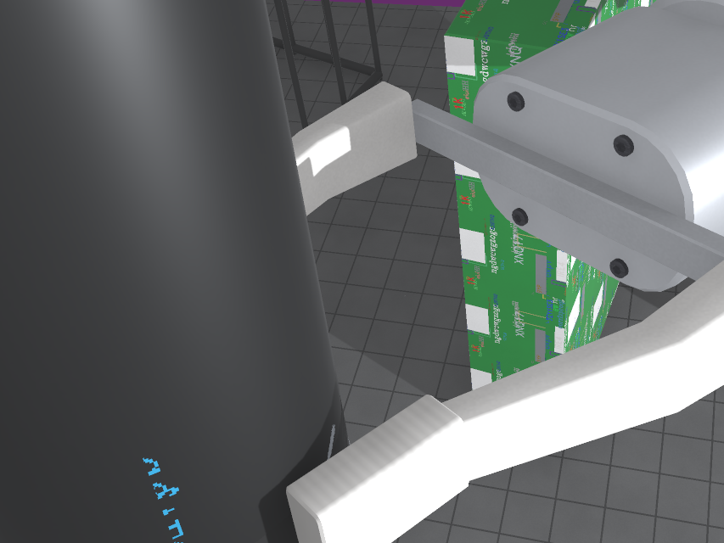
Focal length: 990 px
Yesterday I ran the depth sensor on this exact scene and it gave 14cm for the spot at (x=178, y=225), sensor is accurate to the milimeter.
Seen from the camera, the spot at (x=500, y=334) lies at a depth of 56.7cm.
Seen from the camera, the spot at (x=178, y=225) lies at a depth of 14cm.
